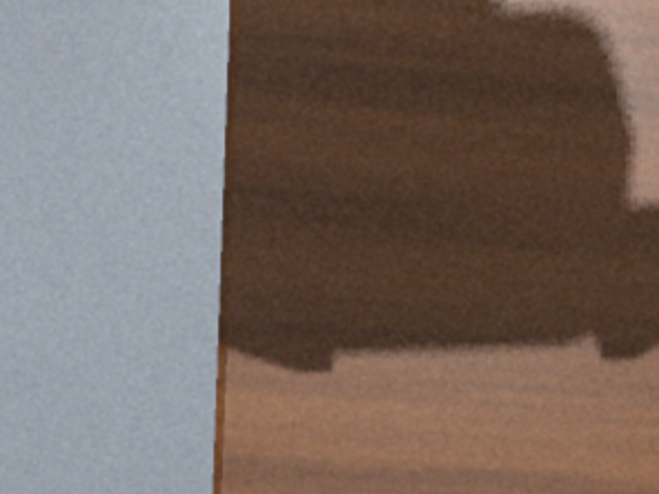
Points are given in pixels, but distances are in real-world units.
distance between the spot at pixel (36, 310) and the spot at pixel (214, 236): 5.8in.
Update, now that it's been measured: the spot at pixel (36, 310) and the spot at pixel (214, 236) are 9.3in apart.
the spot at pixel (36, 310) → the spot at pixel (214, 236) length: 9.3in.
